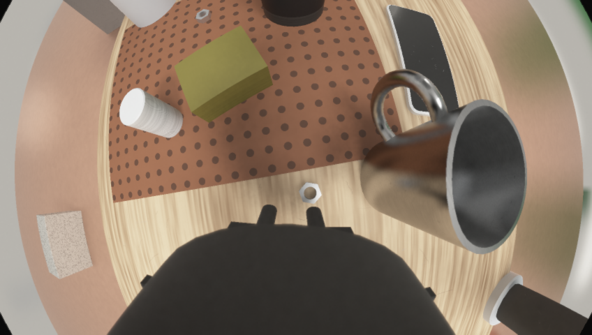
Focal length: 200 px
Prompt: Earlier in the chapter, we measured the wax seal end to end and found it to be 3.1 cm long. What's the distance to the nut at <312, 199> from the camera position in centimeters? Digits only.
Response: 16.3

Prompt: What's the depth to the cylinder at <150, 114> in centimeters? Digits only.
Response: 12.6

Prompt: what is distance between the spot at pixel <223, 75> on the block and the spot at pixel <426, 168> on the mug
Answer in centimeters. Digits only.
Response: 14.9

